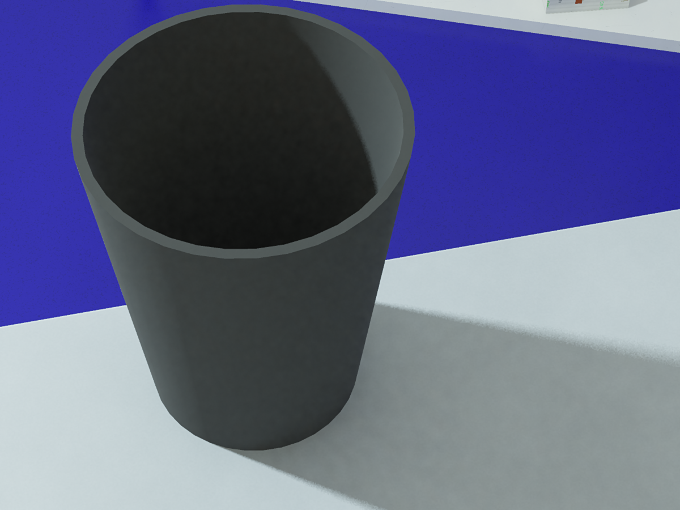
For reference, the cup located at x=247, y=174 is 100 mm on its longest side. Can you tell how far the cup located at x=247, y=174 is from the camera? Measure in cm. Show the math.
Actual span = 10.0 cm (from the question)
Endpoints: (199, 10), (342, 408)
Apparent span = sqrt((342 - 199)**2 + (408 - 10)**2) = 423 px
Focal length ~ 1830 px
Distance from the camera = focal length * actual span / apparent span = 1830 * 10.0 / 423 = 43.3 cm
